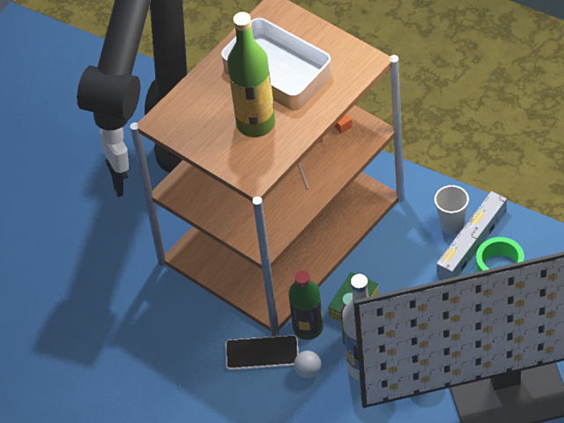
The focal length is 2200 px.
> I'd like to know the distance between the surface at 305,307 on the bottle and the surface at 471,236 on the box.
Measured in 3D, the distance from the surface at 305,307 on the bottle to the surface at 471,236 on the box is 41 cm.
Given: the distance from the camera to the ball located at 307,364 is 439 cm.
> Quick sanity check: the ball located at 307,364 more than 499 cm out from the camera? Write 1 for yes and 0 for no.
0
